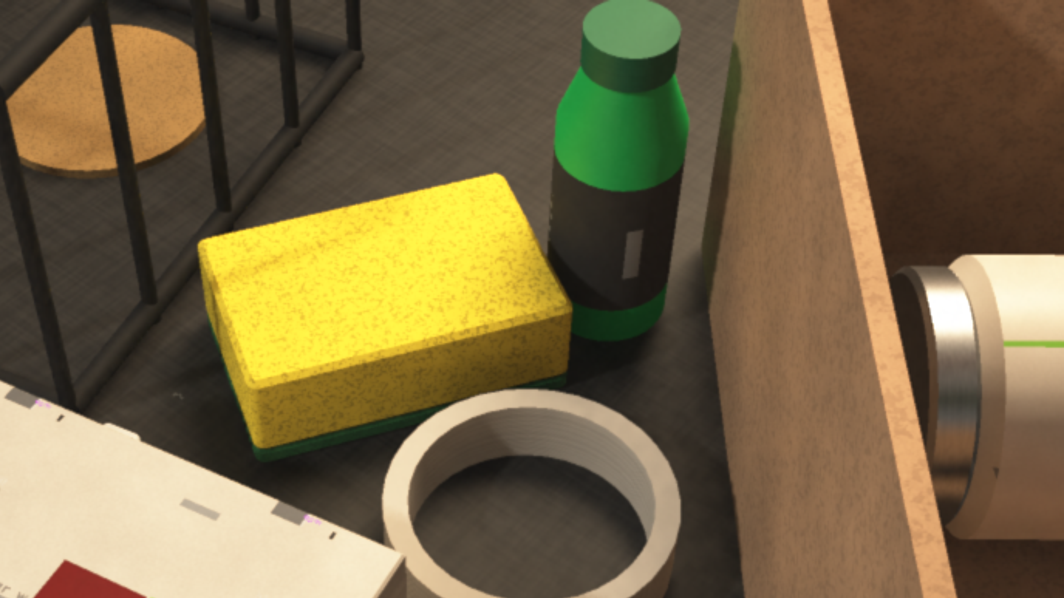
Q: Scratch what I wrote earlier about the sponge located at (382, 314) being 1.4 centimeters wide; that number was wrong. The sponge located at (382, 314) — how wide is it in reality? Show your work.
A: Distance ≈ 60.2 cm
Endpoints: (363, 204), (417, 422)
Size in pixels = √((417 - 363)² + (422 - 204)²) = 225 px
Focal length ≈ 1790 px
True size = distance × size in pixels / focal length = 60.2 × 225 / 1790 = 7.6 cm
